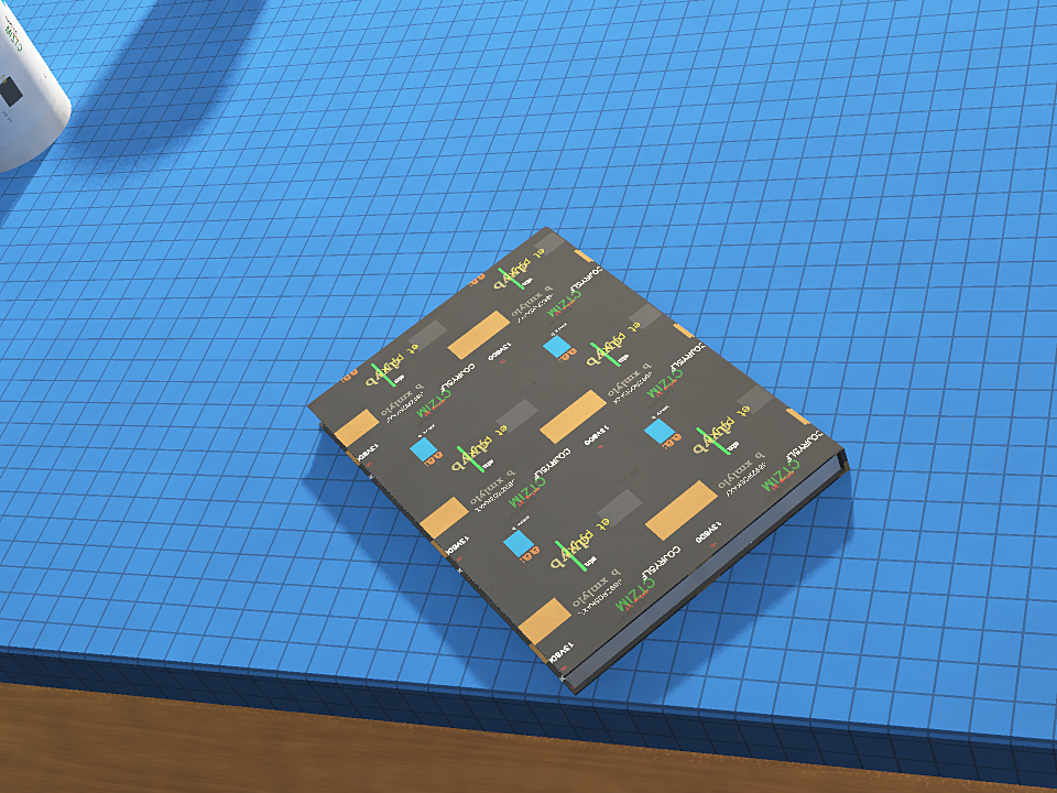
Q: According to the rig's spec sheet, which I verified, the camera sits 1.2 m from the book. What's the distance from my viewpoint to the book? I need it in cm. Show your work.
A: Distance = 120.0 cm (given)
No estimate is needed, so the answer is 120.0 cm.
